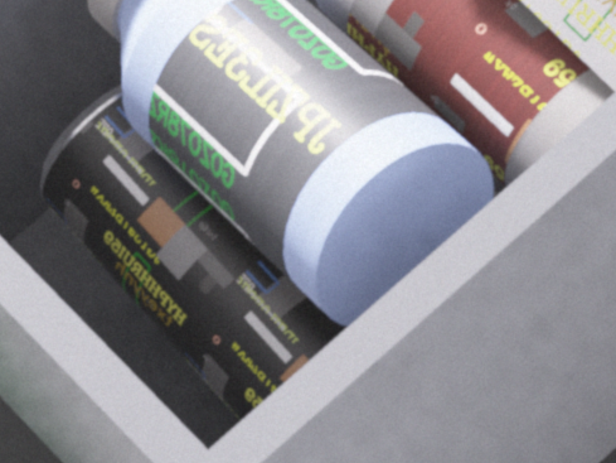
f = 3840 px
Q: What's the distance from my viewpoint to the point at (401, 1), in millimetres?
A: 1085
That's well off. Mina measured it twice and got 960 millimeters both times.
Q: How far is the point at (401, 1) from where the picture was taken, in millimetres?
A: 960
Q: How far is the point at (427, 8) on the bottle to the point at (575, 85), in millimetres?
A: 44
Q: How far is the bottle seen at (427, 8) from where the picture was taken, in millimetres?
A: 957
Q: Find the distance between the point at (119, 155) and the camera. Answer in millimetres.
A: 990
